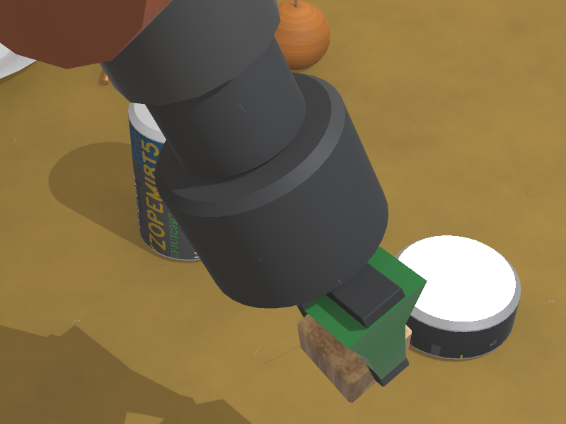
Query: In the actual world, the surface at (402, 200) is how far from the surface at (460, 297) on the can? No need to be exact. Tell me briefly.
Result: About 14 cm, straight-line.
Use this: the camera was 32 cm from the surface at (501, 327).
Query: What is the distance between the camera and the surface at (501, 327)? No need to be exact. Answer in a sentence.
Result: The depth is 32 cm.
